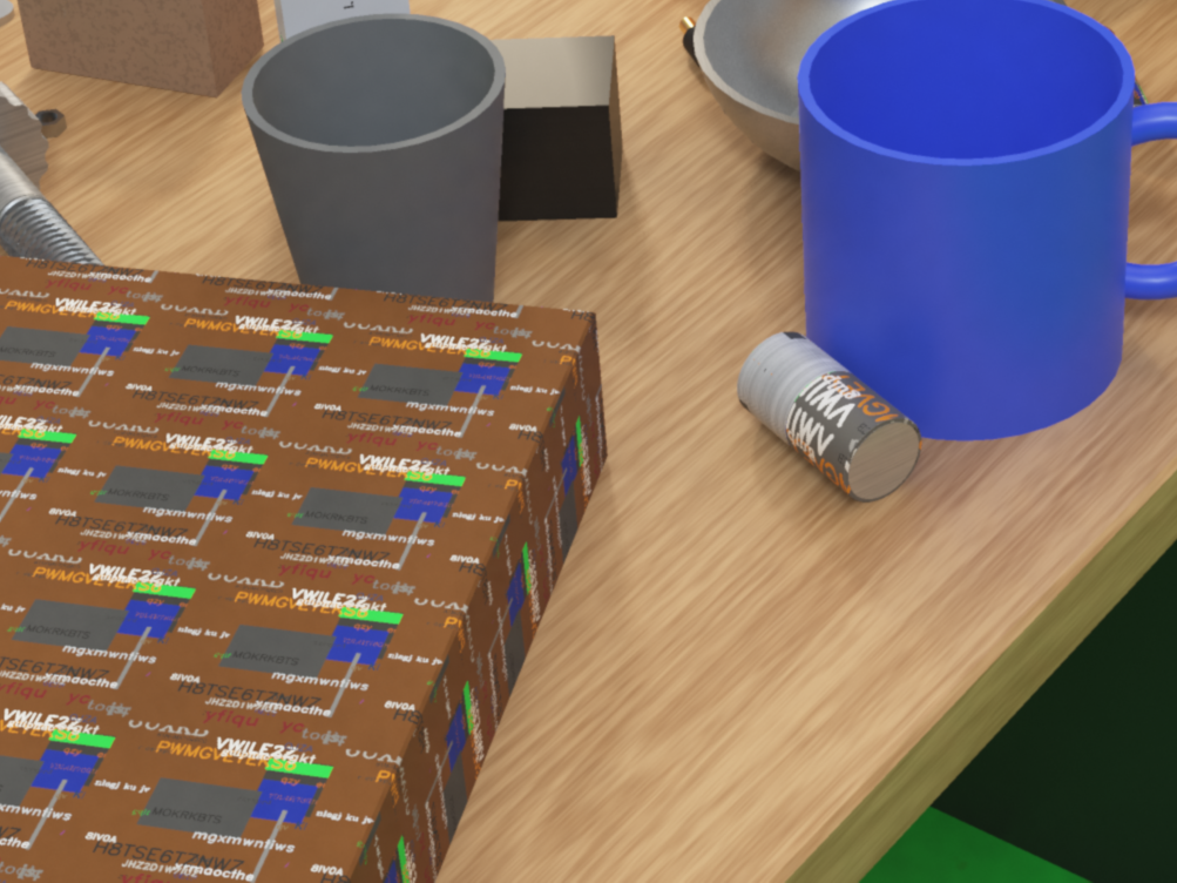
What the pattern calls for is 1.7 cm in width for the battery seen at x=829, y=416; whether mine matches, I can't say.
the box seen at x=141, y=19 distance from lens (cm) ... 100.6
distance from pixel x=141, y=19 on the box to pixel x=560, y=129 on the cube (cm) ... 16.7
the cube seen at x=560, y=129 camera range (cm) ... 92.3
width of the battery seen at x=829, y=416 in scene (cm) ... 2.5
